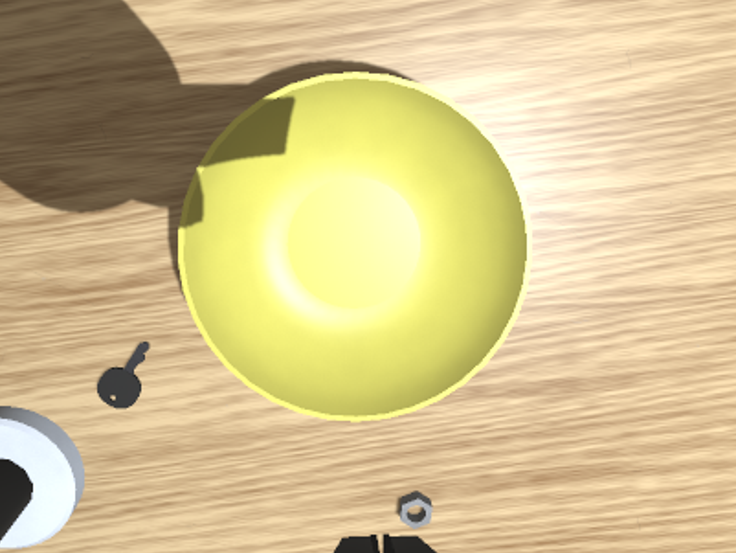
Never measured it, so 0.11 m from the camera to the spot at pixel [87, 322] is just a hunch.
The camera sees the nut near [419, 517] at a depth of 0.465 m.
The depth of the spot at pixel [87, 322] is 0.432 m.
